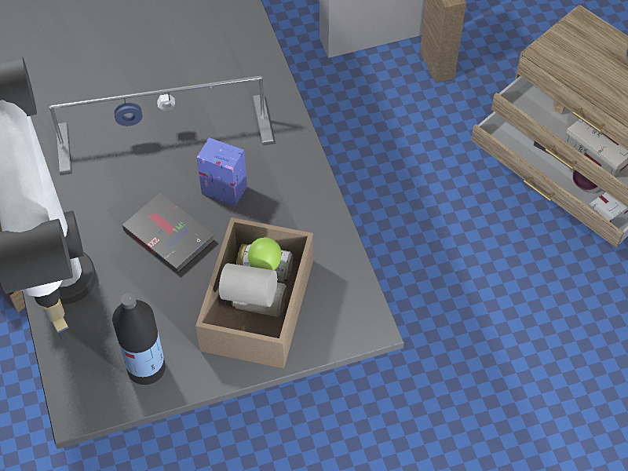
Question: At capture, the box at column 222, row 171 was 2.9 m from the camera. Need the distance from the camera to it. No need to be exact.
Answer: 2.9 m

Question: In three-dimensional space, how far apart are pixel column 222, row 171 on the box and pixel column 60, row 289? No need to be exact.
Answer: 0.5 m

